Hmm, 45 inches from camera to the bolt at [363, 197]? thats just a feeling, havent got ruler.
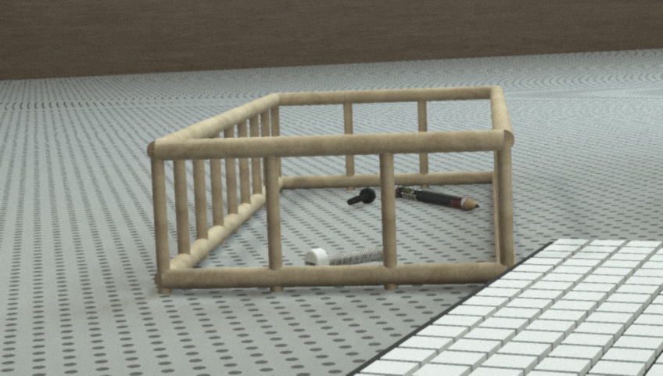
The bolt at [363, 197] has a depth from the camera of 39.9 inches.
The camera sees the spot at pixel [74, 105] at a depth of 96.2 inches.
